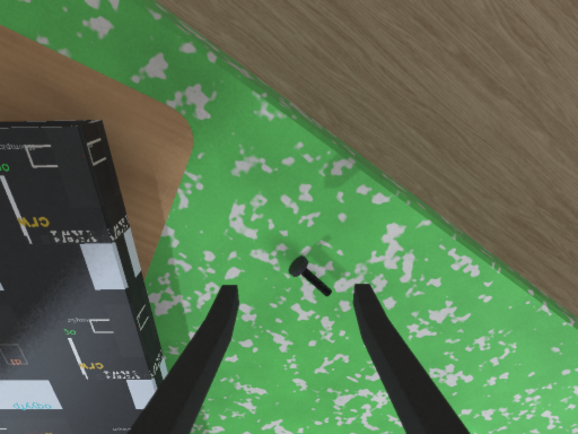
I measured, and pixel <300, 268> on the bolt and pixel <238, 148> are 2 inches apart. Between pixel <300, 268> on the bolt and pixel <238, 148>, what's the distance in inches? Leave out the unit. 2
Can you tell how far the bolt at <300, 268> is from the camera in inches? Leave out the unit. 5
